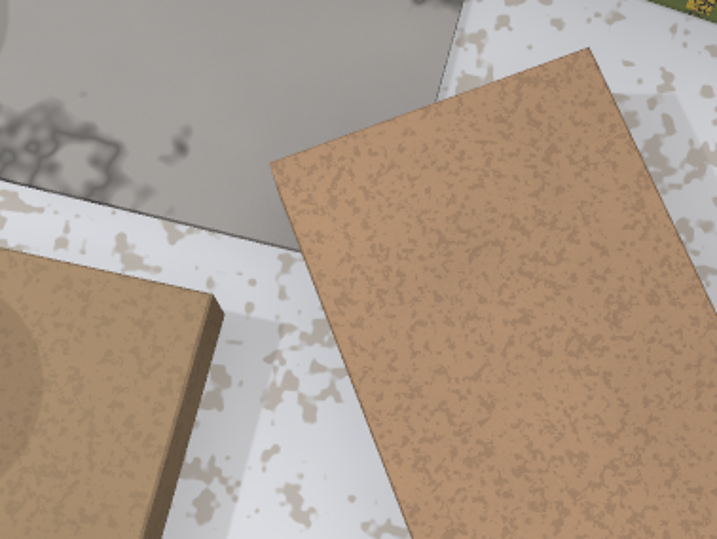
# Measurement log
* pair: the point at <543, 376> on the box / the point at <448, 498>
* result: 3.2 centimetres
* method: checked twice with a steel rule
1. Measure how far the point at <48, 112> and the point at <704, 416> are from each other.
16.9 centimetres.
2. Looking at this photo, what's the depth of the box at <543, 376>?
24.2 centimetres.
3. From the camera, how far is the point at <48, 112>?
29.1 centimetres.
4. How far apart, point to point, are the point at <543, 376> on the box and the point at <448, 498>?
3.2 centimetres.
